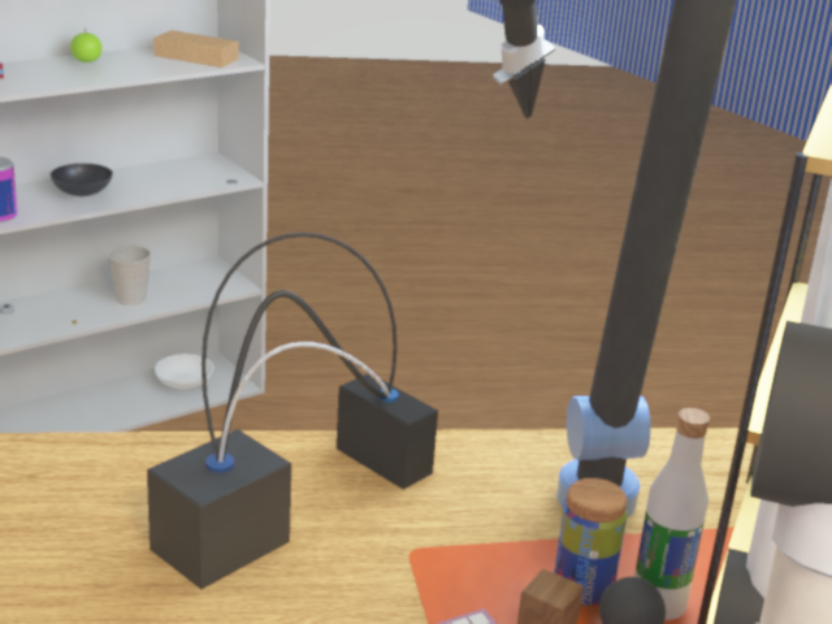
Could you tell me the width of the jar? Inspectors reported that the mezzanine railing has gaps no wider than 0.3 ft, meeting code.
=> 0.2 ft
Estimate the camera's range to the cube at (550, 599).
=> 4.2 ft
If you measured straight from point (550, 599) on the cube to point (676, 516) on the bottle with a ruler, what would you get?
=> 0.5 ft
